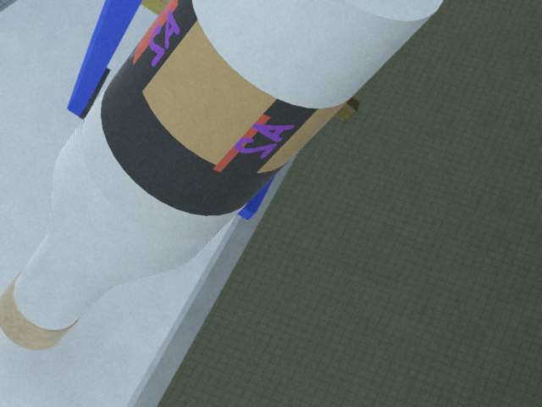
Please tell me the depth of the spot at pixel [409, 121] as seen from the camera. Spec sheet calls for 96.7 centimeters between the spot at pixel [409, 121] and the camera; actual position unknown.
168.7 centimeters.
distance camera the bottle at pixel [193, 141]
34.2 centimeters.
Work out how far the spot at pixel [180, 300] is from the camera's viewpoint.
50.7 centimeters.
